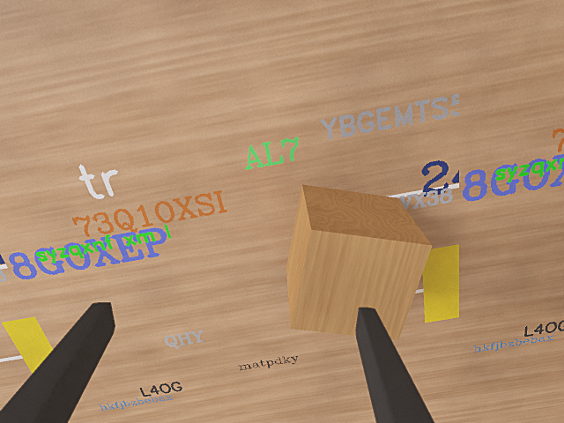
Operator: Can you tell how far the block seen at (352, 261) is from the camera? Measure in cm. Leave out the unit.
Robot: 18.6
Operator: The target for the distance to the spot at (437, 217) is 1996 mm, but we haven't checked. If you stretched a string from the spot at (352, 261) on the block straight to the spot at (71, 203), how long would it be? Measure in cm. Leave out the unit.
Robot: 16.1
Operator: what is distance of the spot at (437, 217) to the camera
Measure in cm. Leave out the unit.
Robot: 24
